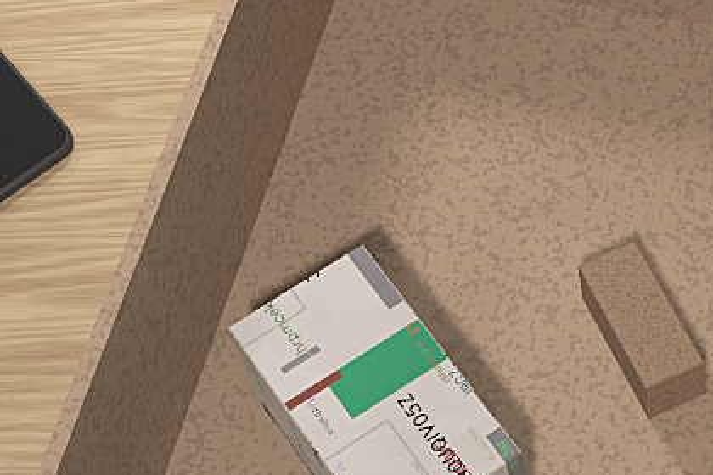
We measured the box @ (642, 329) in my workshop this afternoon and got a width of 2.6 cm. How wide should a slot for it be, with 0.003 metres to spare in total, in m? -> 0.029
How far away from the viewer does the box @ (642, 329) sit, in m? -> 0.805
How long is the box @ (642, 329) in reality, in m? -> 0.06
